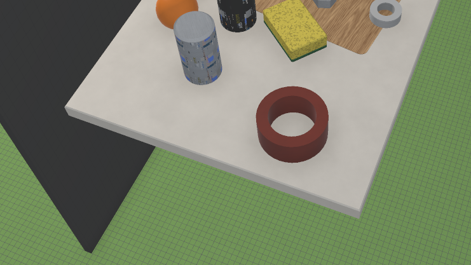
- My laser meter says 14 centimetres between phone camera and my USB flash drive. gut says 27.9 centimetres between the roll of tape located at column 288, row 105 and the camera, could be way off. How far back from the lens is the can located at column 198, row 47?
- 109.4 centimetres.
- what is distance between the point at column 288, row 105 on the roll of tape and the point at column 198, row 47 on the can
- 17.2 centimetres.
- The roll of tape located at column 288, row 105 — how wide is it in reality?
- 11 centimetres.
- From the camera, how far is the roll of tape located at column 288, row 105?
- 112.1 centimetres.
